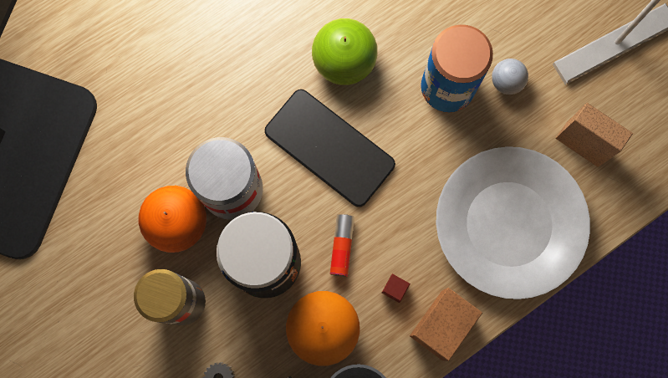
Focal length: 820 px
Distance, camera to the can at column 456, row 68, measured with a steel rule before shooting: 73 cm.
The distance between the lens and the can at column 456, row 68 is 73 cm.
